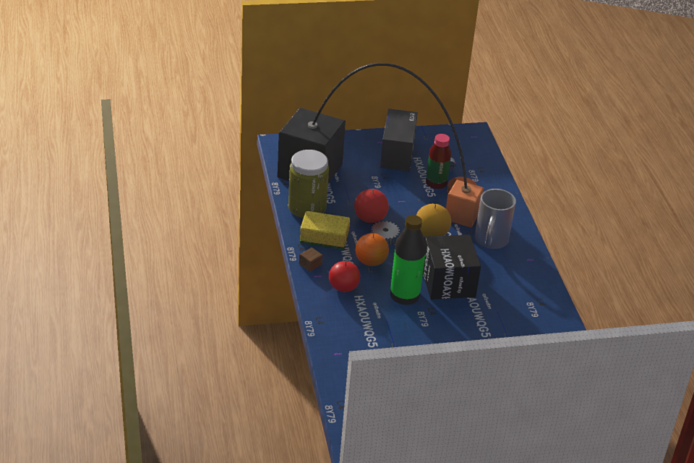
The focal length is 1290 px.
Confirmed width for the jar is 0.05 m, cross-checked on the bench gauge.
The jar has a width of 0.05 m.
